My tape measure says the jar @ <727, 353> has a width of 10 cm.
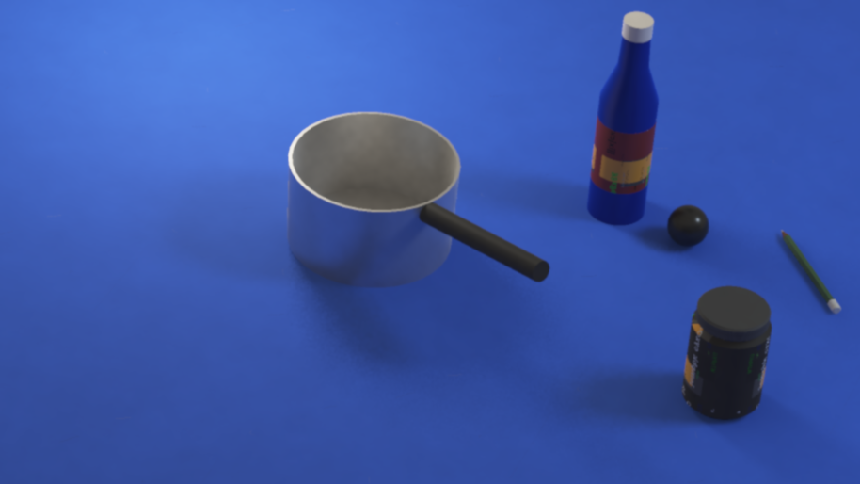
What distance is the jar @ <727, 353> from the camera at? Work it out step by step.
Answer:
Actual size ≈ 10.0 cm, as given
Opposite edges: (687, 347), (766, 358)
Size in the image = √((766 - 687)² + (358 - 347)²) = 80 px
Focal length ≈ 3570 px
Depth = focal length · actual size / size in the image = 3570 · 10.0 / 80 = 446.2 cm
